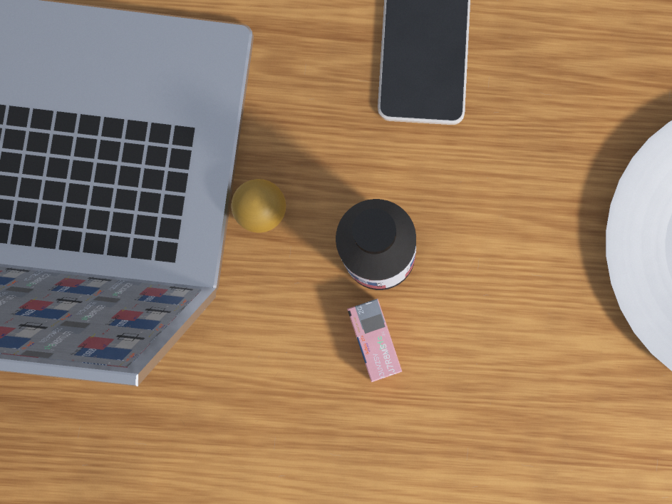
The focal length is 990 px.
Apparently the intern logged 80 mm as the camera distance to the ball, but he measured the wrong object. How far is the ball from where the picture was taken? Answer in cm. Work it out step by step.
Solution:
True size ≈ 4.2 cm
Edge pixels: (239, 224), (277, 186)
Apparent size = √((277 − 239)² + (224 − 186)²) = 54 px
Distance = focal length × true size / apparent size = 990 × 4.2 / 54 = 77.0 cm
